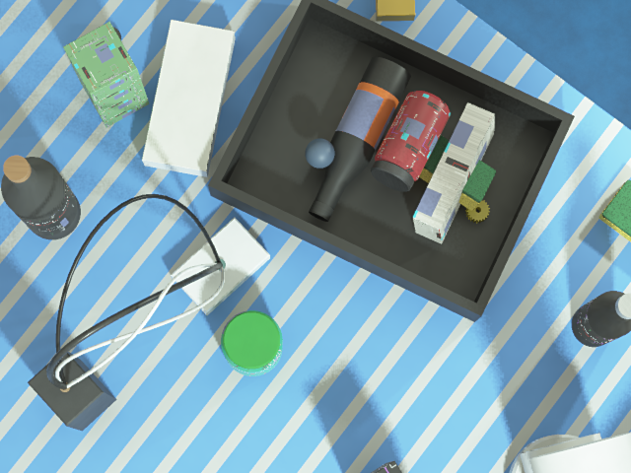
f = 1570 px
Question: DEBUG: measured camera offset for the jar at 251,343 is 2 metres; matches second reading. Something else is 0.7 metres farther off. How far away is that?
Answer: That comes to 2.7 metres.

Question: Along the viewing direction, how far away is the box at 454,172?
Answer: It's 2.05 metres away.

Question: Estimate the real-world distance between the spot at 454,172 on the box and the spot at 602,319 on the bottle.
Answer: I get 0.27 metres.

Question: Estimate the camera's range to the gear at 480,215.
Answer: 2.12 metres from the camera.

